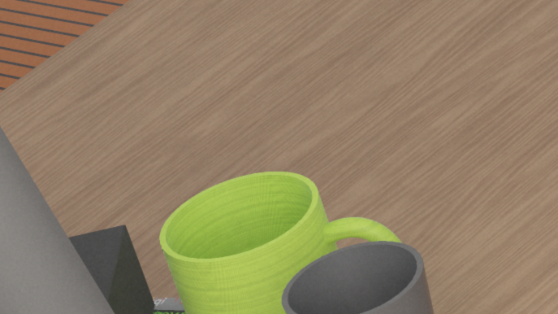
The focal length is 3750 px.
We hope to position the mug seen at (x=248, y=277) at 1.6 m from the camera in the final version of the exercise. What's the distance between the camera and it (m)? about 1.8 m
